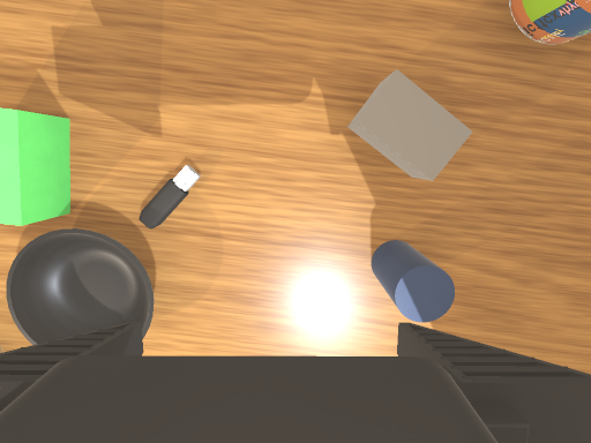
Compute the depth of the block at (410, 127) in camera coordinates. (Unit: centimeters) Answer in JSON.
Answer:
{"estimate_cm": 21.1}
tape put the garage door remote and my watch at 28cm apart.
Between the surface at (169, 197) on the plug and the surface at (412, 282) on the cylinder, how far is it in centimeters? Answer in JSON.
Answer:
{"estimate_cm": 17}
